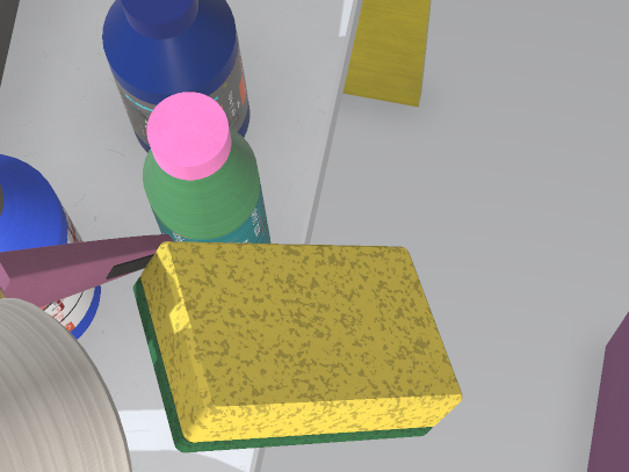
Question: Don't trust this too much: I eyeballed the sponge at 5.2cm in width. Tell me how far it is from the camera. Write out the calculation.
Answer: Actual size ≈ 6.6 cm
Opposite edges: (291, 244), (305, 443)
Size in pixels = √((305 - 291)² + (443 - 244)²) = 199 px
Focal length ≈ 1430 px
Distance from the camera = focal length · actual size / size in pixels = 1430 · 6.6 / 199 = 47.4 cm
